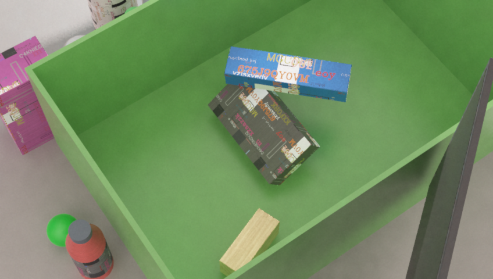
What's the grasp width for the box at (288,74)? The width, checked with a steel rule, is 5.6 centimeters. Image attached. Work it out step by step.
Physical span = 5.6 cm, as given
There's nothing to calculate: the width is 5.6 cm.
